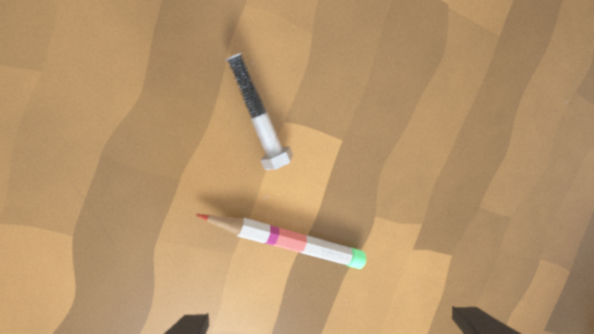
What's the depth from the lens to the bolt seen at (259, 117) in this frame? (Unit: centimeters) roughly 14.7cm
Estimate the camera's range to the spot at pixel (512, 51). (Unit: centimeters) roughly 18.7cm
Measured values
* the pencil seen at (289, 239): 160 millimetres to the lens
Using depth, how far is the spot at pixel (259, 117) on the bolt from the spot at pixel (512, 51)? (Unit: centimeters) roughly 13.9cm
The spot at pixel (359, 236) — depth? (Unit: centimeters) roughly 18cm
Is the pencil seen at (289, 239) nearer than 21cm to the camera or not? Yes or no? yes
